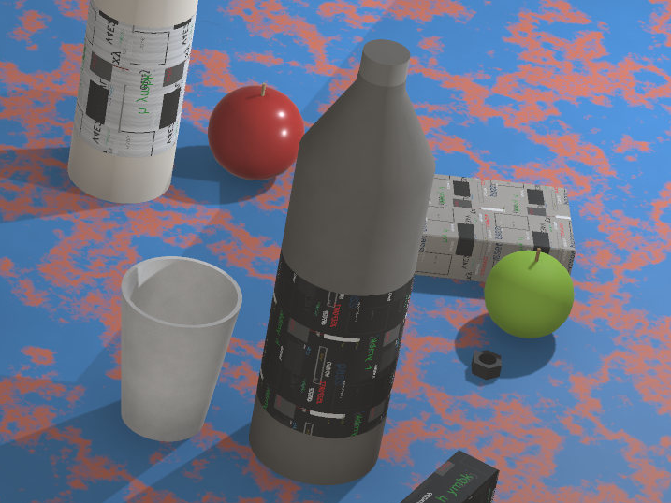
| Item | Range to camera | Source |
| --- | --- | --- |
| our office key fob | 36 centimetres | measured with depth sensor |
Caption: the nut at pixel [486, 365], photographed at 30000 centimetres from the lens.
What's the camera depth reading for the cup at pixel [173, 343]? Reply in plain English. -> I'd estimate 244 centimetres.
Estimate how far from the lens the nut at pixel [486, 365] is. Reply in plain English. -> Roughly 261 centimetres. The 30000 centimetres figure must have the wrong number or unit.
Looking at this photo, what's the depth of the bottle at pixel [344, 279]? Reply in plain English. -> I'd estimate 239 centimetres.
